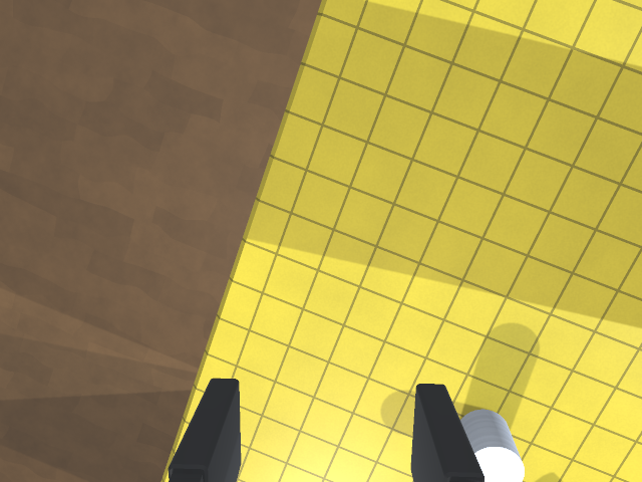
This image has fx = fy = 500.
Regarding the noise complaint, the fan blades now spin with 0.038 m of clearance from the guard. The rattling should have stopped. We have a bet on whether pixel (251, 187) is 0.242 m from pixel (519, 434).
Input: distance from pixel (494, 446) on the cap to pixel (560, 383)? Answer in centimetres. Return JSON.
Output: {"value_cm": 3.8}
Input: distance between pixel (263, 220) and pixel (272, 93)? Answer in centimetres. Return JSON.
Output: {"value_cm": 94.2}
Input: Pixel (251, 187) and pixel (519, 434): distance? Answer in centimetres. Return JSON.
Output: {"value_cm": 98.1}
